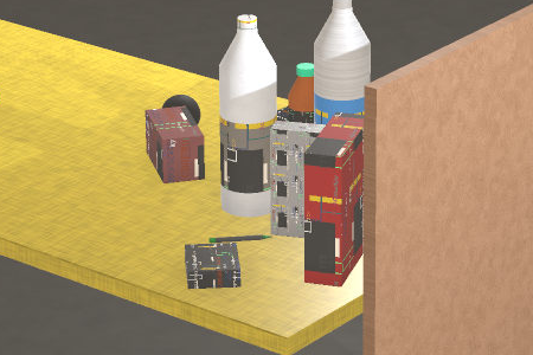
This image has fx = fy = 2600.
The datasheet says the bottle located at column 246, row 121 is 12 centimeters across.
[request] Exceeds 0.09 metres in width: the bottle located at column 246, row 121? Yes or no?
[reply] Yes
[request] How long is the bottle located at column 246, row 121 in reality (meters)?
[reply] 0.44 metres
